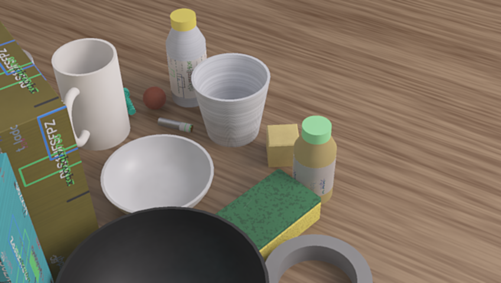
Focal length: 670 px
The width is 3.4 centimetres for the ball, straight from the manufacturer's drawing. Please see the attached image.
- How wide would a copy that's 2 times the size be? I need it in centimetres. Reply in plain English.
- That would be 6.8 centimetres.
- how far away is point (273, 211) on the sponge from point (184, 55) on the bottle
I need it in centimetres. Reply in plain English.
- A straight line from point (184, 55) on the bottle to point (273, 211) on the sponge would be 27.9 centimetres long.
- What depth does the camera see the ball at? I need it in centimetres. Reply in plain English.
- The z-distance from the camera to the ball is 98.6 centimetres.
